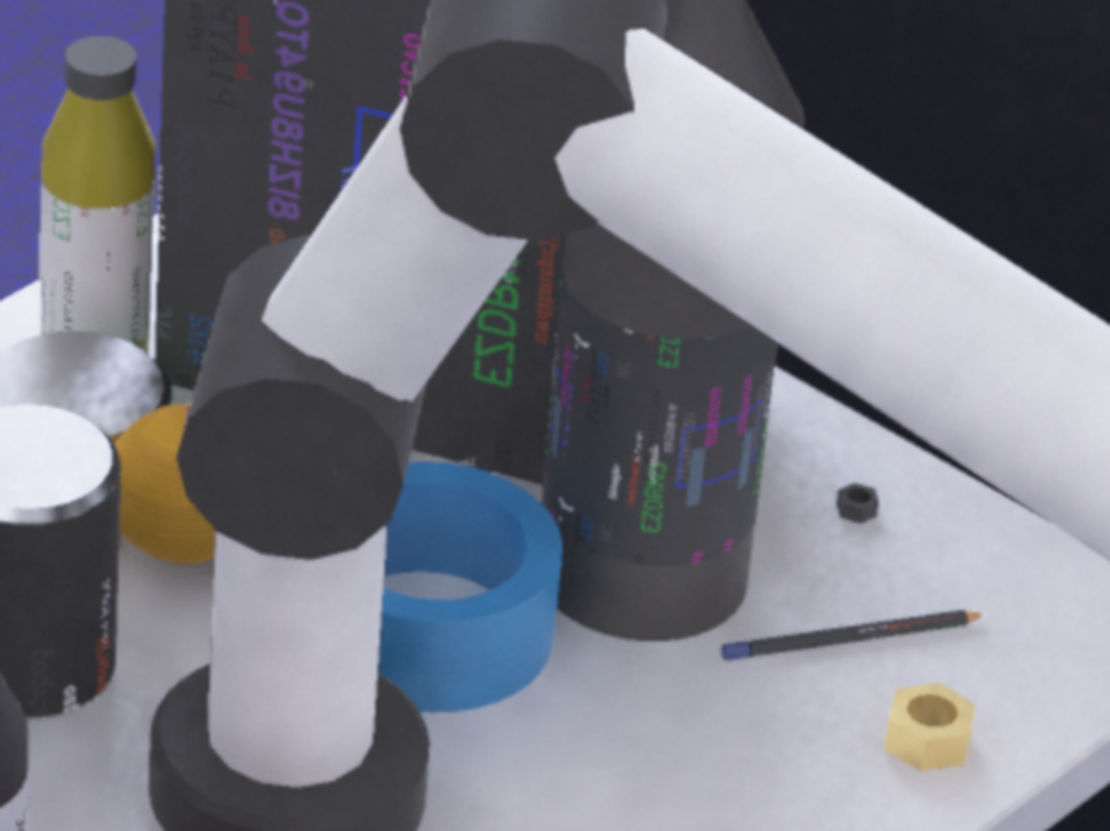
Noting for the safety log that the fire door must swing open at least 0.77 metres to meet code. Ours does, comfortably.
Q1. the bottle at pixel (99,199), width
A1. About 0.05 metres

